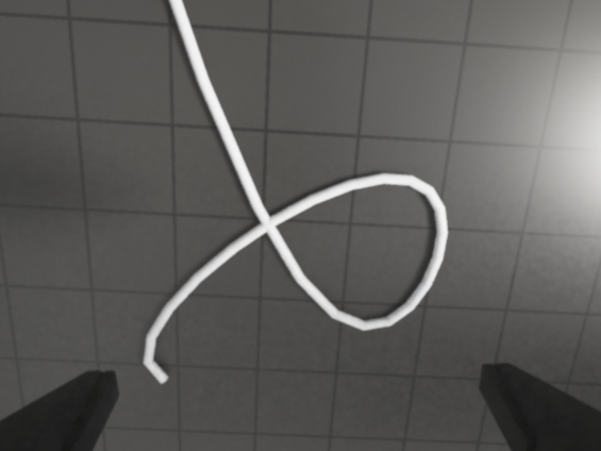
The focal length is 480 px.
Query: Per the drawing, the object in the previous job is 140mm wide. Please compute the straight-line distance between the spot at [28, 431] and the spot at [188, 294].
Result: 135mm.
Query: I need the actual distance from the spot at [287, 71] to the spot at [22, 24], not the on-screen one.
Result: 98mm.
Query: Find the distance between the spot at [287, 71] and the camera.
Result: 180mm.
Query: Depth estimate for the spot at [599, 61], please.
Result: 179mm.
